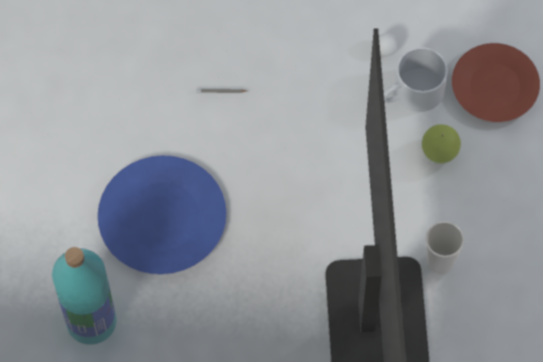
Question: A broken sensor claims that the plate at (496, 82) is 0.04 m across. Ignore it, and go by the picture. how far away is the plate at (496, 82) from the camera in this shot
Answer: Its depth is about 3.7 m.

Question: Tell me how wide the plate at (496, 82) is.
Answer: Probably around 0.16 m.

